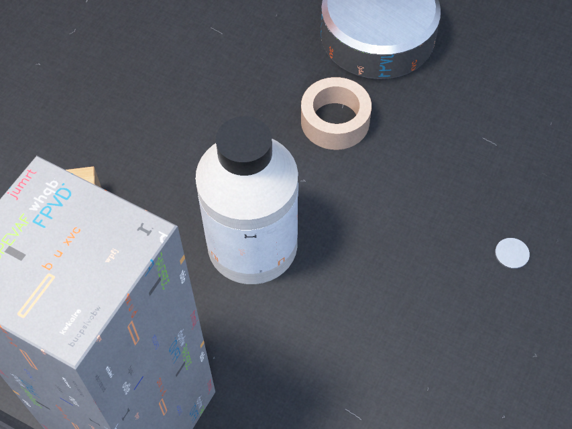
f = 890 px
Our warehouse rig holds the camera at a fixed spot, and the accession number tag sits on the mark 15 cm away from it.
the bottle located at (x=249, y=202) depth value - 48.7 cm
